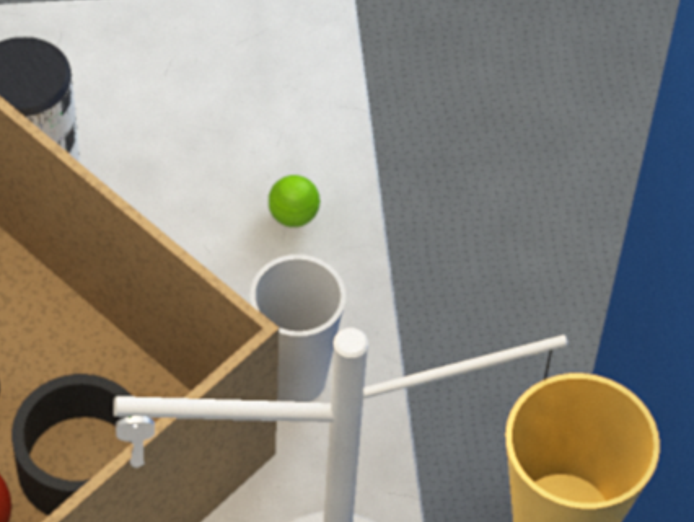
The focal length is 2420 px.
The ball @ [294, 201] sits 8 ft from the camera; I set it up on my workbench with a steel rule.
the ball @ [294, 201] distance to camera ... 8 ft
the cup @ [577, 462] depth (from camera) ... 6.7 ft
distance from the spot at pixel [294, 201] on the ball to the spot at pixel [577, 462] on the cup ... 1.7 ft
